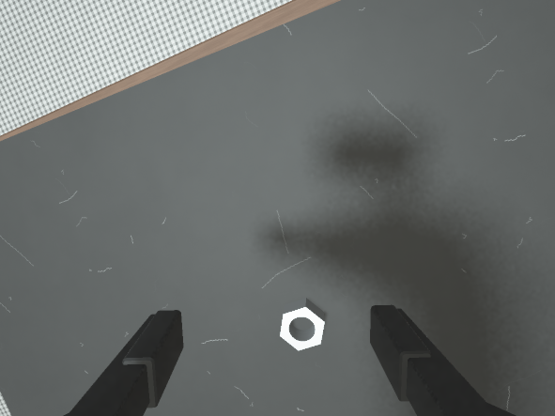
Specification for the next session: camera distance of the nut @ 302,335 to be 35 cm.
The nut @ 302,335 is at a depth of 27 cm.
